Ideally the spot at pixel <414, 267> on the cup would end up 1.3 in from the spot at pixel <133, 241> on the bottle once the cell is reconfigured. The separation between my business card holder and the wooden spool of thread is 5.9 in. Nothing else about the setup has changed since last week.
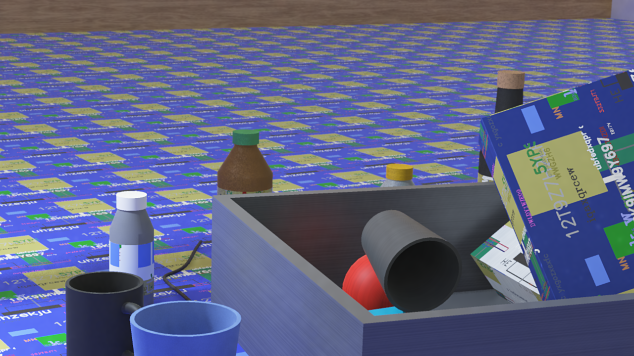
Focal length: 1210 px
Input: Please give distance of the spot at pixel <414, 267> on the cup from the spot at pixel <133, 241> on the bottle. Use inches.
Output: 11.7 in
